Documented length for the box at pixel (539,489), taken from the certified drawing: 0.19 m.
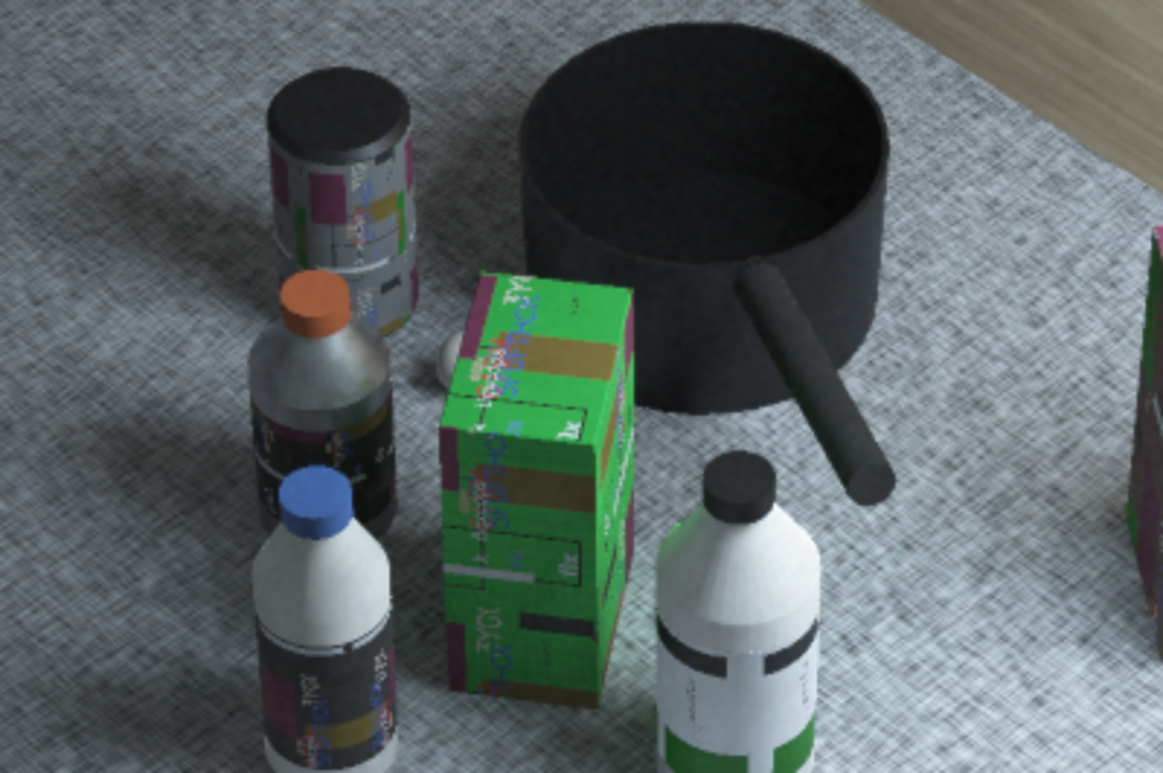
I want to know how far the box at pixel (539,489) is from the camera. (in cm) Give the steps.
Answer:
Actual span = 19.0 cm, as given
Endpoints: (536, 280), (536, 701)
Span in pixels = 701 - 280 = 421 px
Focal length ≈ 5260 px
Distance = focal length * actual span / span in pixels = 5260 * 19.0 / 421 = 237.4 cm
